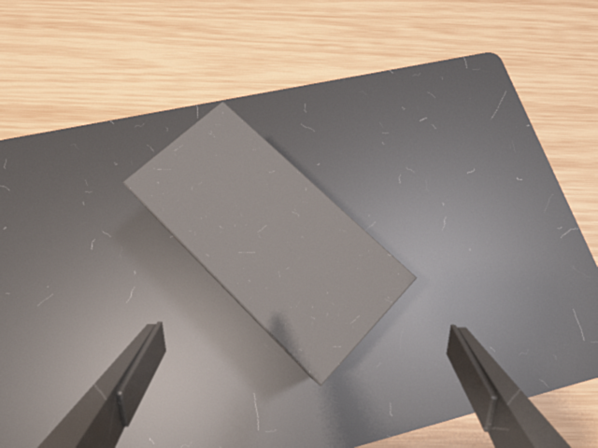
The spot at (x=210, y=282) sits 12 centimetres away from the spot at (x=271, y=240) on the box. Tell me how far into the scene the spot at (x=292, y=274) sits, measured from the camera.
That's 29.6 centimetres.
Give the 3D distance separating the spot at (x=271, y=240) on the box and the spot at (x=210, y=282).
Using the given value, 12 centimetres.
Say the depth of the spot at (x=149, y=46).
That's 47.4 centimetres.
